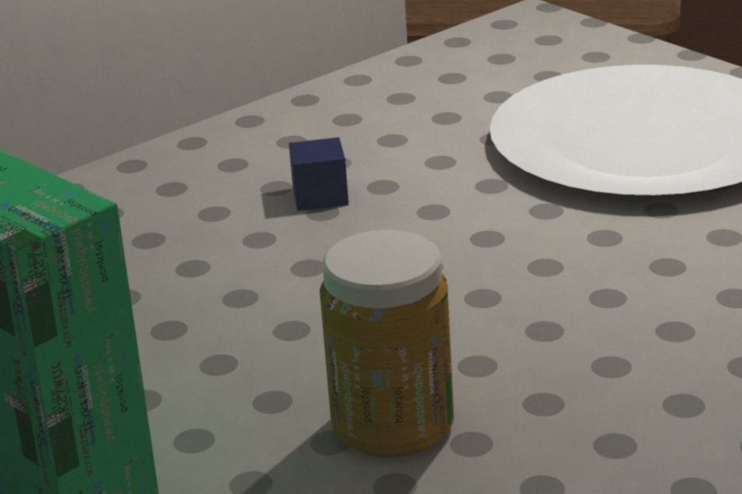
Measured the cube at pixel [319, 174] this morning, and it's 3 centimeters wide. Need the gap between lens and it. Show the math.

True size = 3.0 cm (as stated)
Edge pixels: (292, 177), (345, 171)
Size in the image = √((345 − 292)² + (177 − 171)²) = 53 px
Focal length ≈ 1690 px
Depth = focal length × true size / size in the image = 1690 × 3.0 / 53 = 95.7 cm
